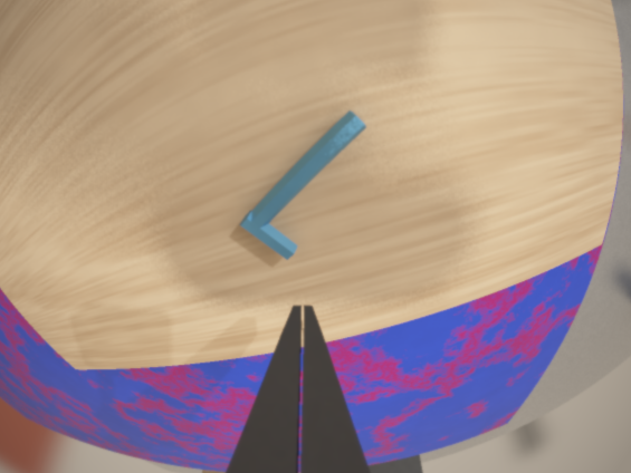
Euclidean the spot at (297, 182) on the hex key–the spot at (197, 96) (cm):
4.8
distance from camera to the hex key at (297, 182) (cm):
9.6
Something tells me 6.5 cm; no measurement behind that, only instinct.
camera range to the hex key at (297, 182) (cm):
9.6
